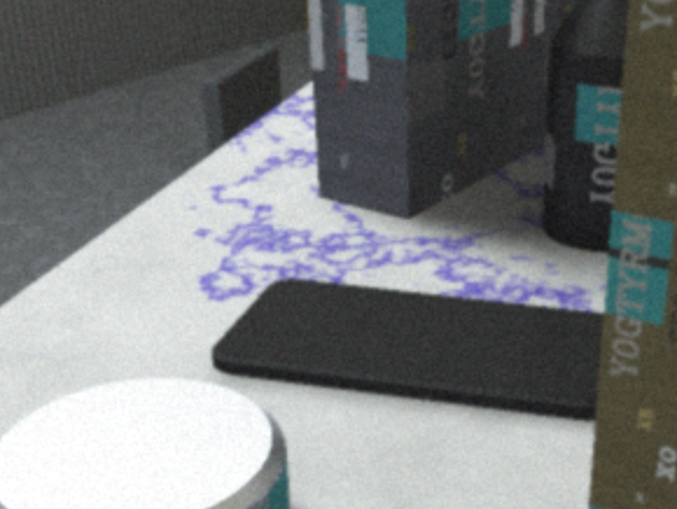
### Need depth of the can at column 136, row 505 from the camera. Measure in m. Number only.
0.296

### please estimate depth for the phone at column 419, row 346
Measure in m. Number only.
0.425

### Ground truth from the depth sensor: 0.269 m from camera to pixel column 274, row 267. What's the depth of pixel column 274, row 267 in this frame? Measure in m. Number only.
0.269

